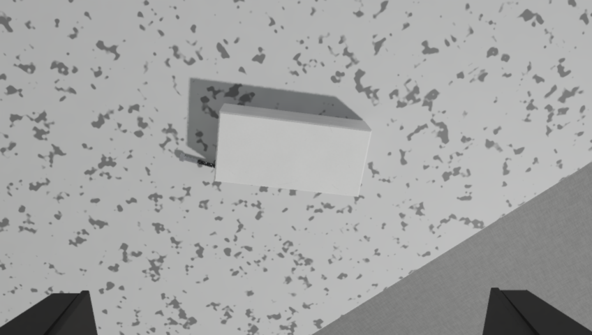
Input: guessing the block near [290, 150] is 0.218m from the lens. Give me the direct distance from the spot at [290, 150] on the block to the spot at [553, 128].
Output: 0.168m.
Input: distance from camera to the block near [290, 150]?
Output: 0.235m.
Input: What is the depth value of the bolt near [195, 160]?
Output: 0.256m.
